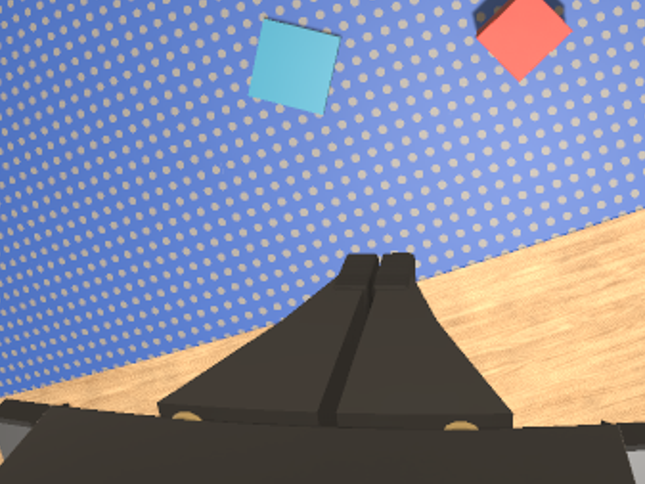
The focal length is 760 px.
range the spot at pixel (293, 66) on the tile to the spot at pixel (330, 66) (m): 0.024
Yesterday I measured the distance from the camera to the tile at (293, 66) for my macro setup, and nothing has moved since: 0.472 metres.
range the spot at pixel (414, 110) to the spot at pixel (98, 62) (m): 0.222
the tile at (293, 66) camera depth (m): 0.472
